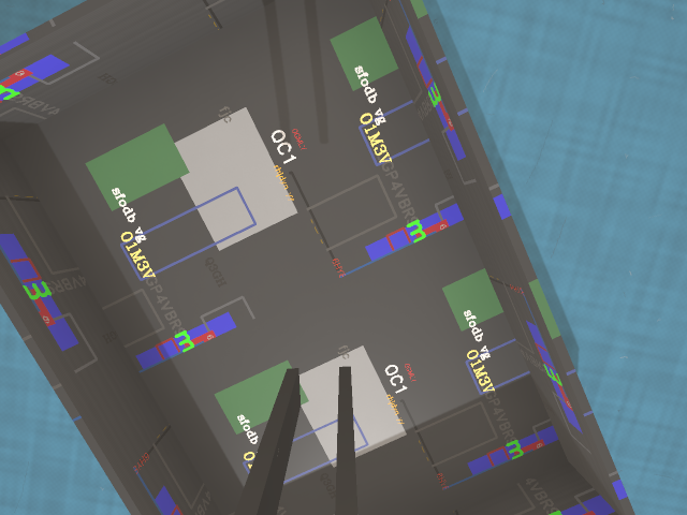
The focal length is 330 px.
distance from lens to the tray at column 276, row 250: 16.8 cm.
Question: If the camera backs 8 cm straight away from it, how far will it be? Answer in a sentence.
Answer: Going by the figure you gave, it's 24.8 cm.

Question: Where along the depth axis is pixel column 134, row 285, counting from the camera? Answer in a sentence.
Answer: The depth of pixel column 134, row 285 is 16.9 cm.

